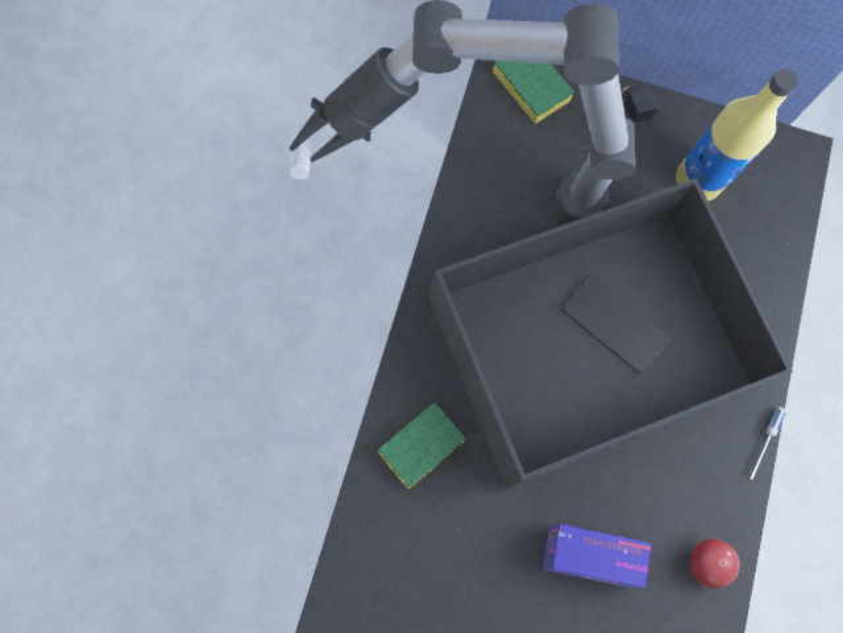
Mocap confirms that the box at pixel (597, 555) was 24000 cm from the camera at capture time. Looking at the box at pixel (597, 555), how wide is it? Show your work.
24000 cm can't be right, so I'll go by the picture.
Depth ~ 120.9 cm
Opposite edges: (592, 579), (602, 533)
Apparent size = sqrt((602 - 592)**2 + (579 - 533)**2) = 47 px
Focal length ~ 930 px
Actual size = depth * apparent size / focal length = 120.9 * 47 / 930 = 6.1 cm
